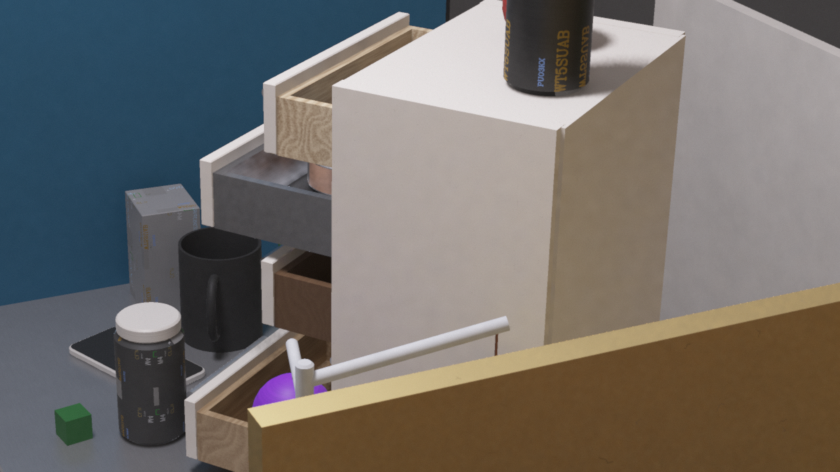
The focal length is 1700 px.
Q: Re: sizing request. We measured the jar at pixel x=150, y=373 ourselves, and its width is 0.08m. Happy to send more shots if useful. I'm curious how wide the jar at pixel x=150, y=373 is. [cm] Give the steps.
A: Real span ≈ 8.0 cm (as stated)
No estimate is needed, so the answer is 8.0 cm.
